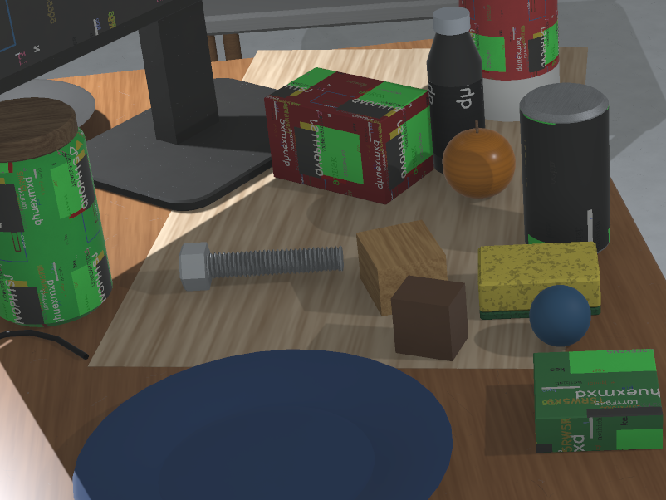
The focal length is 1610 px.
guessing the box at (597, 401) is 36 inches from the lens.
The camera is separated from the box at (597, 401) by 39.8 inches.
